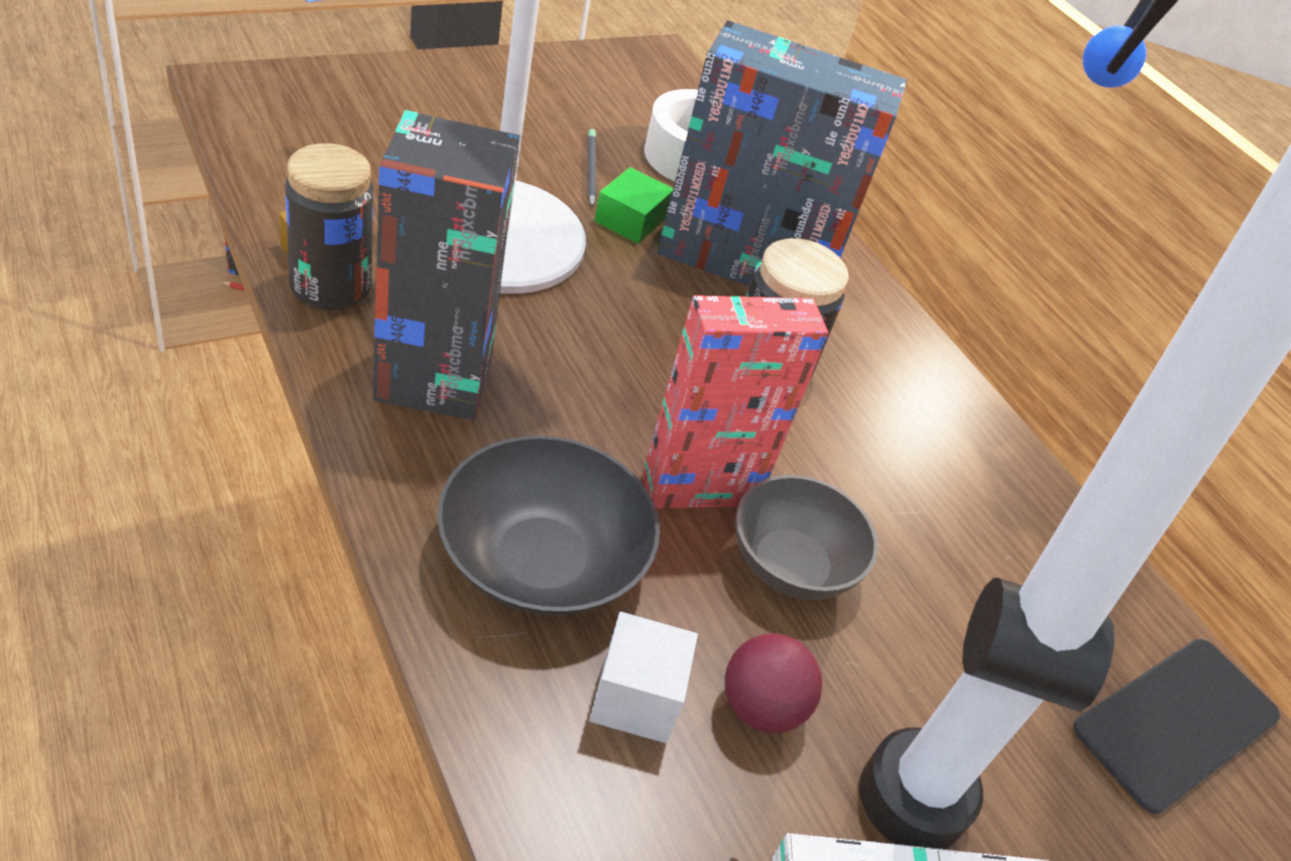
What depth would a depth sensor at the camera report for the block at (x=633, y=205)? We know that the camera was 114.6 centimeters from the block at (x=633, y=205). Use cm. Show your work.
Depth: about 114.6 cm (your figure)
Answer: 114.6 cm
